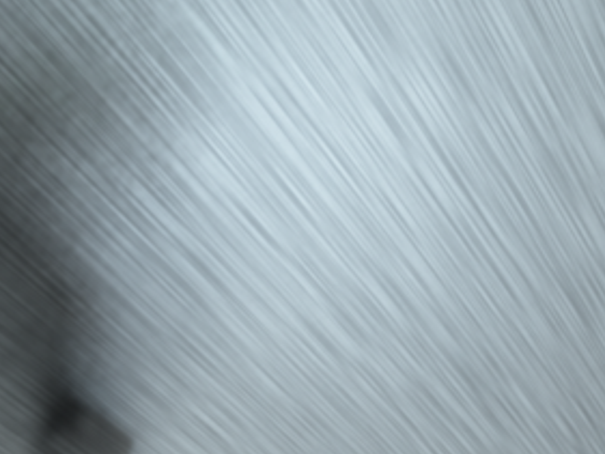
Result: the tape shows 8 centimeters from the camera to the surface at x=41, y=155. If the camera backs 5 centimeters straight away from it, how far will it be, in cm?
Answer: Going by the figure you gave, it's 13 centimeters.
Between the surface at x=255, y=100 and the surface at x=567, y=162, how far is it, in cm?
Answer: The Euclidean distance from the surface at x=567, y=162 to the surface at x=255, y=100 measures 4 centimeters.
